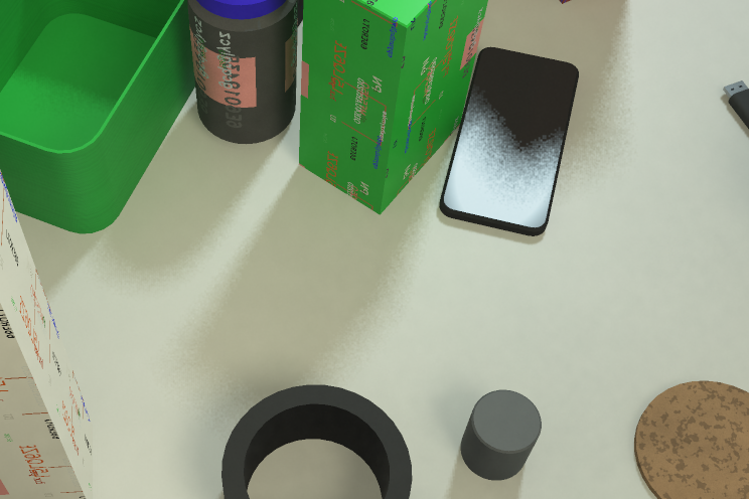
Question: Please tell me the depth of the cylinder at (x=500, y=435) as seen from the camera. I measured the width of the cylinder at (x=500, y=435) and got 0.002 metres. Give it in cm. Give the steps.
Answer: 0.002 metres can't be right, so I'll go by the picture.
Real size: about 3.6 cm
Edge pixels: (468, 422), (532, 448)
Size in the image = sqrt((532 - 468)^2 + (448 - 422)^2) = 69 px
Focal length: about 1130 px
Depth = focal length * real size / size in the image = 1130 * 3.6 / 69 = 59.0 cm
